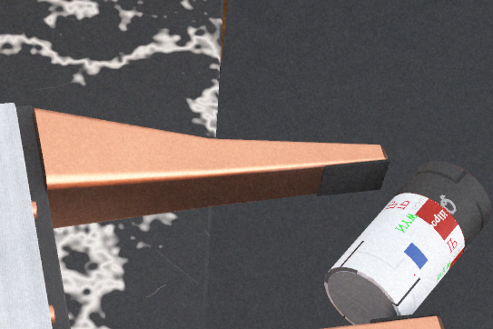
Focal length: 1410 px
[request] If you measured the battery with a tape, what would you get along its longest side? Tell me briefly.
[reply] Around 5.5 cm long.
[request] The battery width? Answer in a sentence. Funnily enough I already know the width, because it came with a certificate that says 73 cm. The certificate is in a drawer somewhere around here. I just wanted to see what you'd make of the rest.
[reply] Roughly 2.5 cm. The 73 cm figure must have the wrong number or unit.
